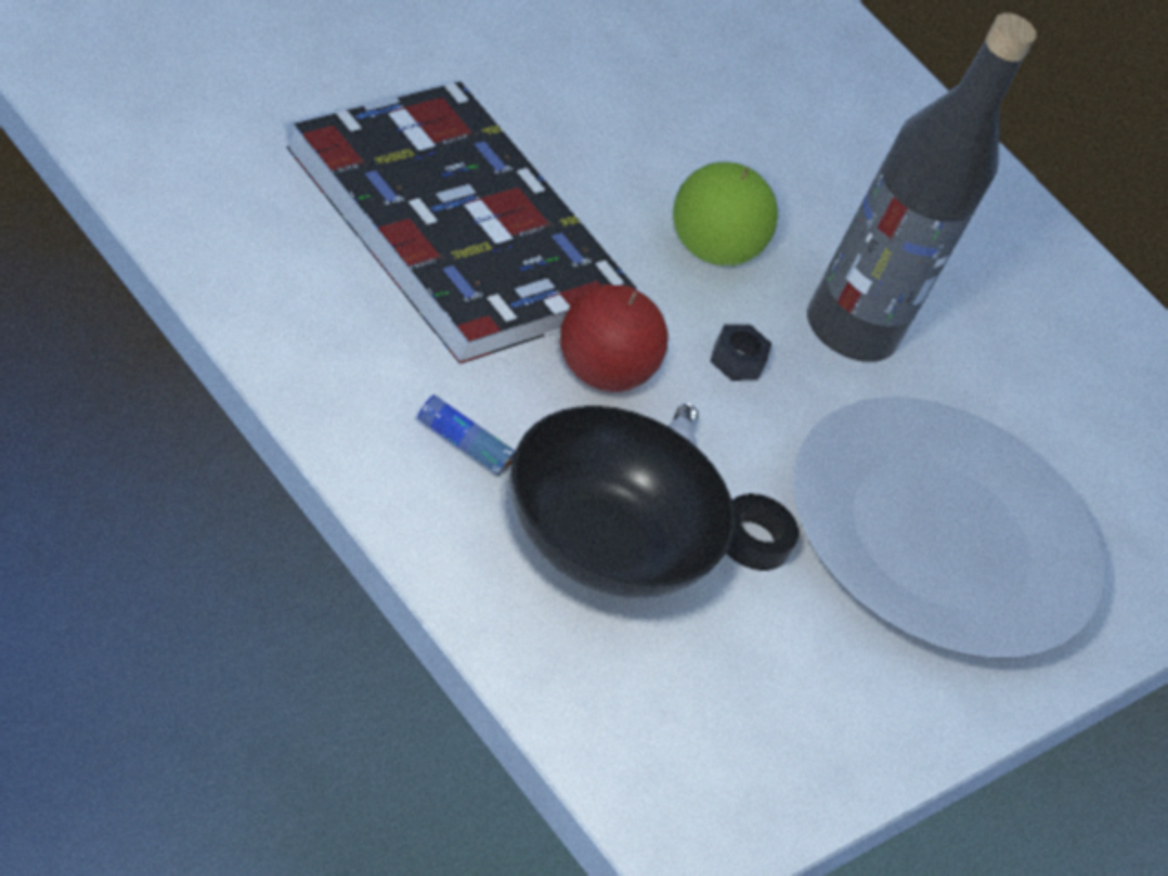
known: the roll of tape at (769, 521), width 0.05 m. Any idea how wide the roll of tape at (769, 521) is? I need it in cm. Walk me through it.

Actual span ≈ 5.0 cm (your figure)
There's nothing to calculate: the width is 5.0 cm.
